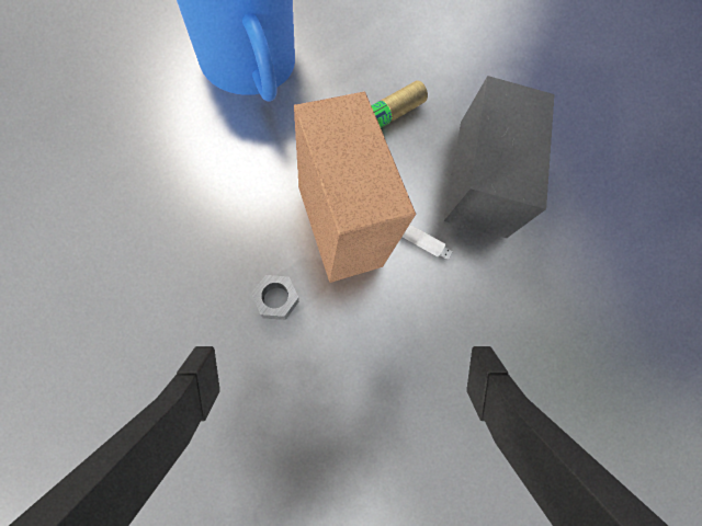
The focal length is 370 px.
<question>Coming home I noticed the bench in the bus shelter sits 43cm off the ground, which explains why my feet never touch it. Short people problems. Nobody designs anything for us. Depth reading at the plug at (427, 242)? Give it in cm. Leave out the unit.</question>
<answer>26</answer>
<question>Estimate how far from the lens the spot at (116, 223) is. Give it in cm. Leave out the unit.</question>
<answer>24.9</answer>
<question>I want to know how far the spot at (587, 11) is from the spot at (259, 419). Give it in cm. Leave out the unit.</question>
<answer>47.4</answer>
